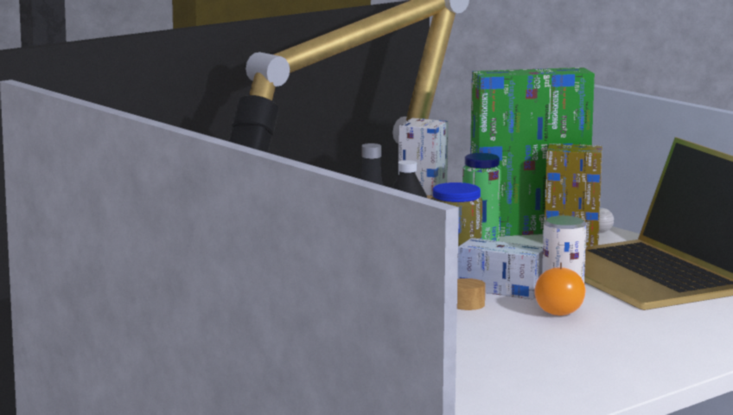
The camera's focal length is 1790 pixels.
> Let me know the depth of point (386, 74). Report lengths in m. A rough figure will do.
About 3.5 metres.
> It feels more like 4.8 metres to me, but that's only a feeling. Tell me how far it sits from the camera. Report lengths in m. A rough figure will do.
About 3.5 metres.
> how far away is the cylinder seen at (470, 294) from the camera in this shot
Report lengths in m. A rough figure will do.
About 2.7 metres.
